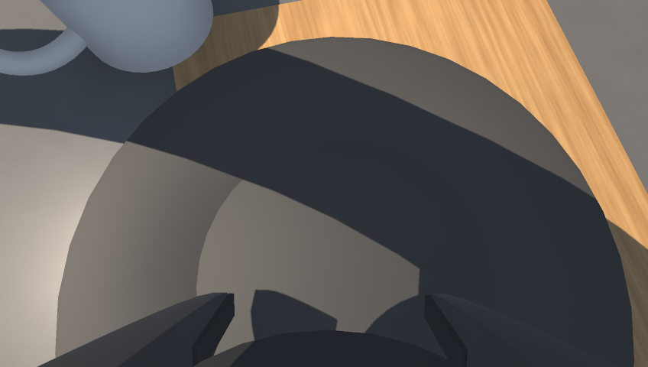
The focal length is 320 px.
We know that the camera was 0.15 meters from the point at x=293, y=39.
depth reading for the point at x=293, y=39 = 0.15 meters
